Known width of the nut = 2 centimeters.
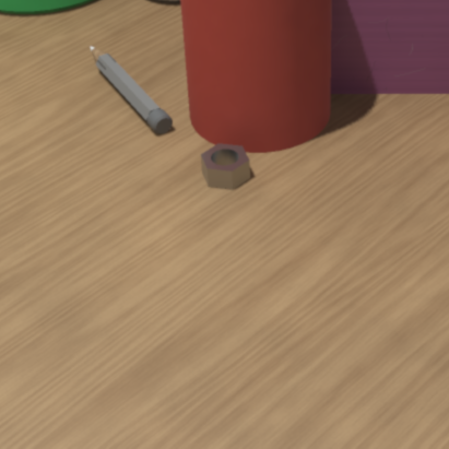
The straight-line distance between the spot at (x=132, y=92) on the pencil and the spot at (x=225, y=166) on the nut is 7.4 centimeters.
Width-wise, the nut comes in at 2 centimeters.
